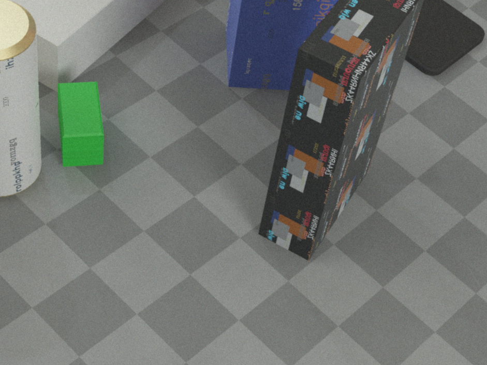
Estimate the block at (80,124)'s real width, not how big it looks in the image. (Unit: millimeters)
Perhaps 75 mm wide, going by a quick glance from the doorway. About 28 mm
